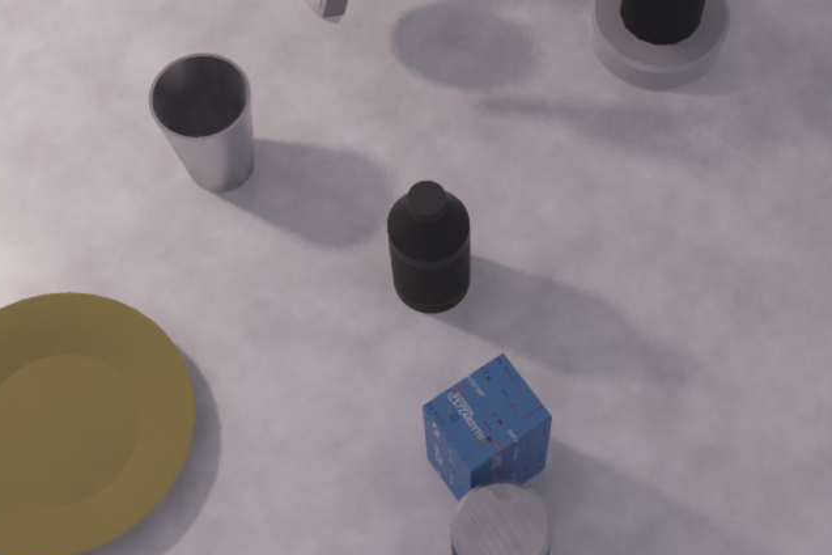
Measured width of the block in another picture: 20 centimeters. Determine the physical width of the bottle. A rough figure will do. 6 centimeters
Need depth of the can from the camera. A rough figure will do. 103 centimeters
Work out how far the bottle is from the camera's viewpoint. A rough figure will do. 112 centimeters
